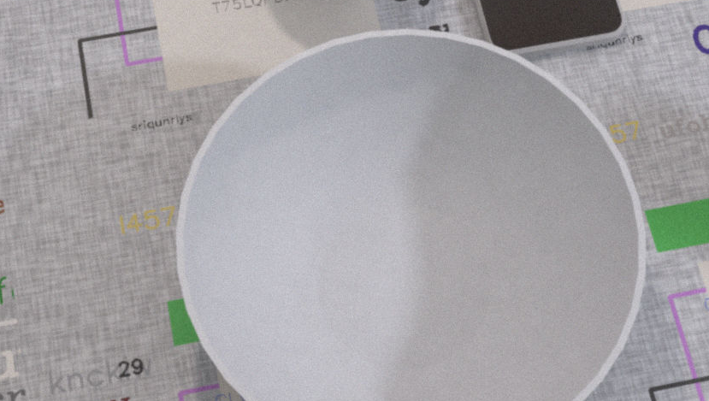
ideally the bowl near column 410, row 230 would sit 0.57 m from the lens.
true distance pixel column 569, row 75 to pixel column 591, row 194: 0.093 m
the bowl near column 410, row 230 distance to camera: 0.628 m
